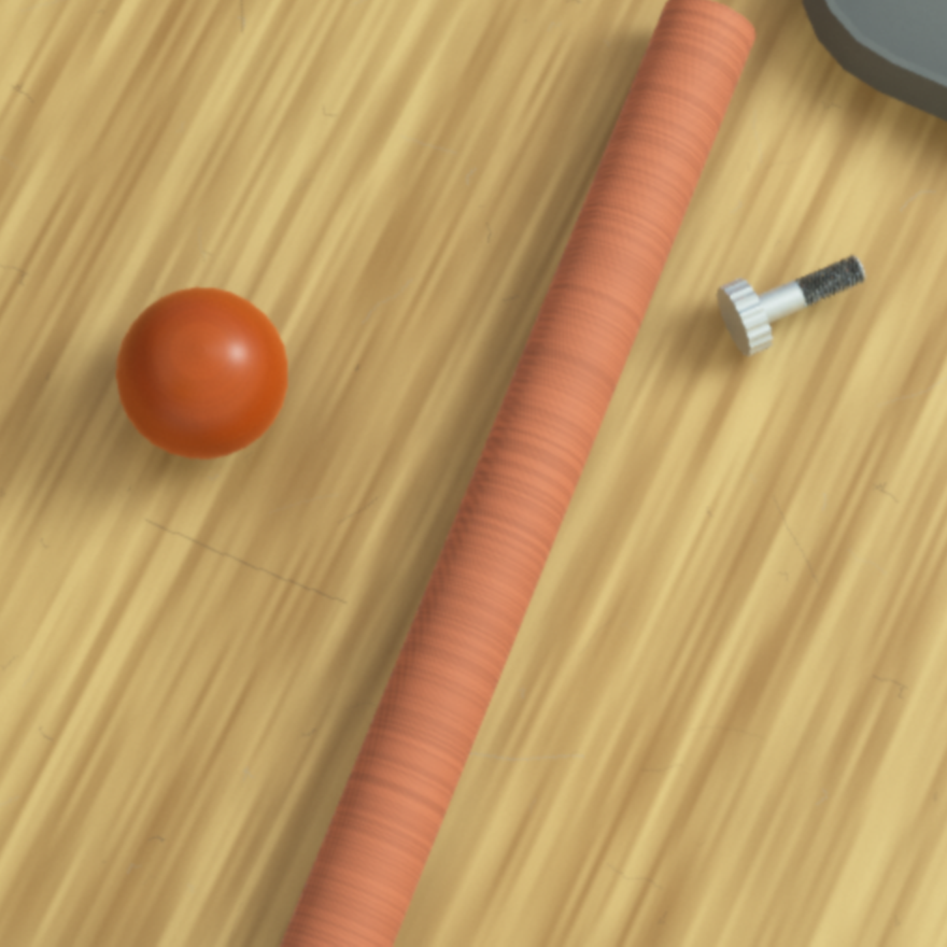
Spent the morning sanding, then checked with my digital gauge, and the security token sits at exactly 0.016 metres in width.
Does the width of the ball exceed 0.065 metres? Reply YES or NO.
NO.
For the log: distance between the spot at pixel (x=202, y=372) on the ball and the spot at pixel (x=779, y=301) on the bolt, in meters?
Approx. 0.15 metres.
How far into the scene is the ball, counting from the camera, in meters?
Approx. 0.8 metres.
